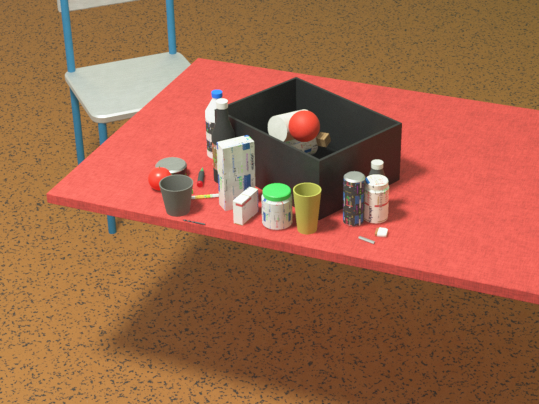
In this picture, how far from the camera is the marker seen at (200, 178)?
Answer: Approximately 3.18 metres.
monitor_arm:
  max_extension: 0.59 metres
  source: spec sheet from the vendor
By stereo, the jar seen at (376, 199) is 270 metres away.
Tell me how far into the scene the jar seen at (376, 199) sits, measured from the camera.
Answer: About 2.96 metres, going by the photo. Is 270 metres a typo?
